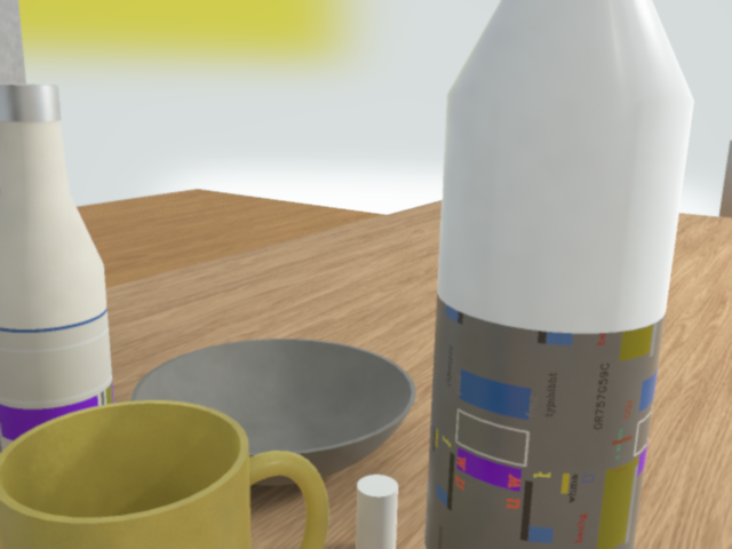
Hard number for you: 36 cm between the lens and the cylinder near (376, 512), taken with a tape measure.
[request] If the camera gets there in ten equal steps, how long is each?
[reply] 3.6 cm
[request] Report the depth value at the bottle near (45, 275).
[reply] 35.3 cm
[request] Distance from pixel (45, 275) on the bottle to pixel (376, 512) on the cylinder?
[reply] 19.9 cm
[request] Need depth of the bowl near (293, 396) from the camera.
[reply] 53.1 cm
